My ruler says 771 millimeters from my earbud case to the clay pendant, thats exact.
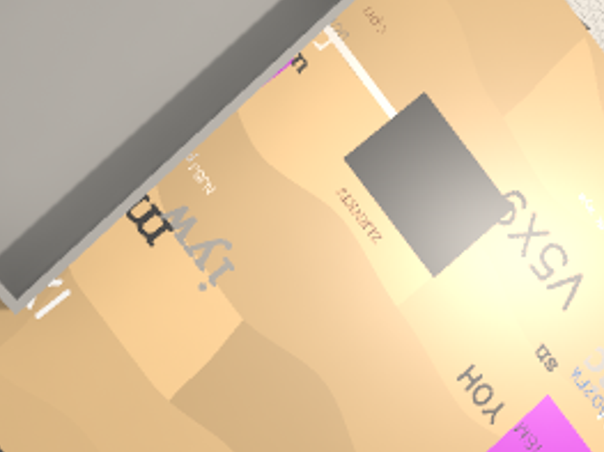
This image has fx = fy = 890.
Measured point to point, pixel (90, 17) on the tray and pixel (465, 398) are 254 millimeters apart.
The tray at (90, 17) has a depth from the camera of 394 millimeters.
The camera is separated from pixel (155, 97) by 404 millimeters.
